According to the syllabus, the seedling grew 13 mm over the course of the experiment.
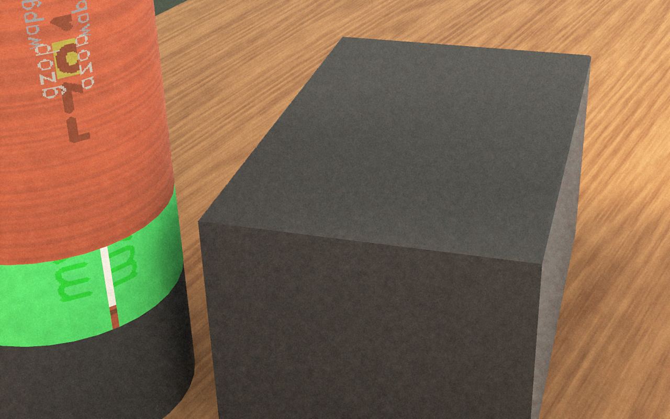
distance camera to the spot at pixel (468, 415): 302 mm.
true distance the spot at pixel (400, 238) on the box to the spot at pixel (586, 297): 129 mm.
